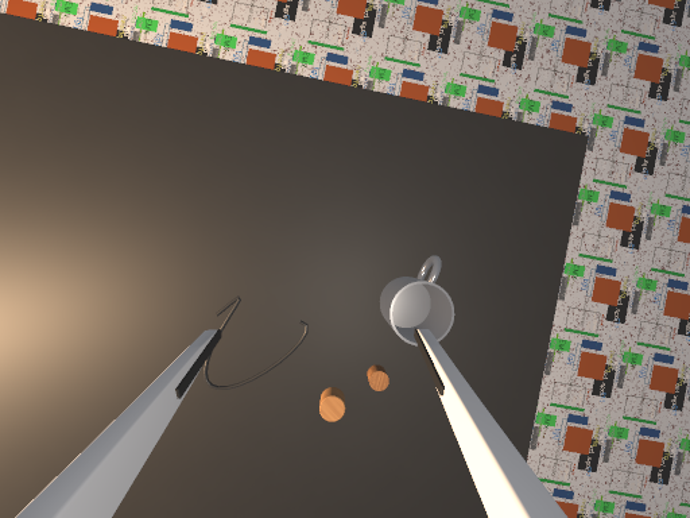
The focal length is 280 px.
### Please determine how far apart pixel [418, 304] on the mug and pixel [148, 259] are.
approx. 0.397 m

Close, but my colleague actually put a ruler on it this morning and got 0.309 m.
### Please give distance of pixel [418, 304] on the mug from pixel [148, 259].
0.309 m

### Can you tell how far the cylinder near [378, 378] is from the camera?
approx. 0.305 m

